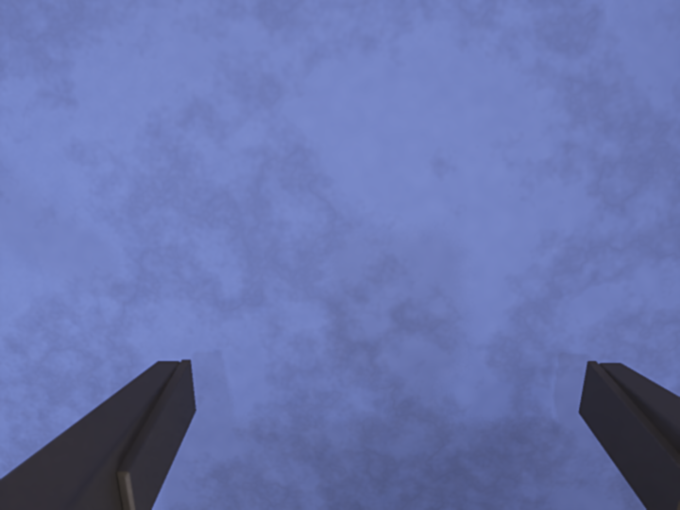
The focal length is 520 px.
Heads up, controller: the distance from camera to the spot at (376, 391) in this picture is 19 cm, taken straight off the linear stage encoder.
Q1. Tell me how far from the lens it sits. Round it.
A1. 19 cm

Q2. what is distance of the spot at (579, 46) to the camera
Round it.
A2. 16 cm

